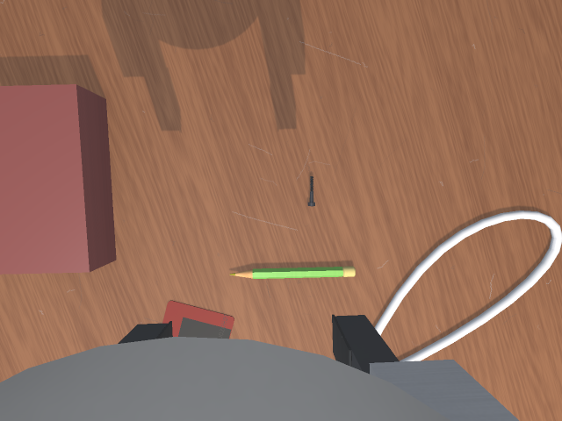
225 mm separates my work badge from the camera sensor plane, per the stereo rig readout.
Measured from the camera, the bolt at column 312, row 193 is 243 mm away.
